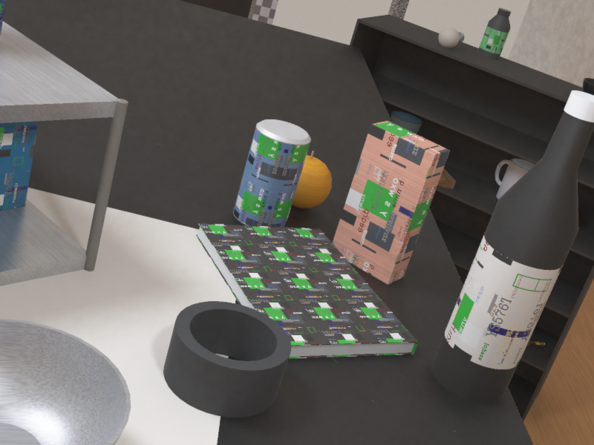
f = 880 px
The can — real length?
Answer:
13cm
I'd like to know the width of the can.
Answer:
6cm
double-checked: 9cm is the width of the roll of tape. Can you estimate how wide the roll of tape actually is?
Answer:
9cm
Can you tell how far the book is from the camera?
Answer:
85cm
